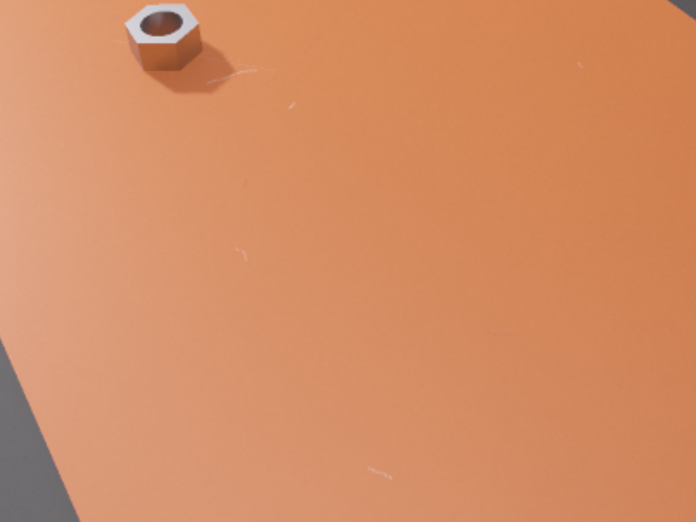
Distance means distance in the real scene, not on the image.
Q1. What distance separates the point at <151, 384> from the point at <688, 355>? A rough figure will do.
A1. 0.12 metres

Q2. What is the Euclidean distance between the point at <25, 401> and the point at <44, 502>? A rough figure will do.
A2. 0.03 metres

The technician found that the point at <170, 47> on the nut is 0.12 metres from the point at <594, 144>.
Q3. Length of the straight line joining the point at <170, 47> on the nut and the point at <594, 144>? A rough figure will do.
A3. 0.12 metres

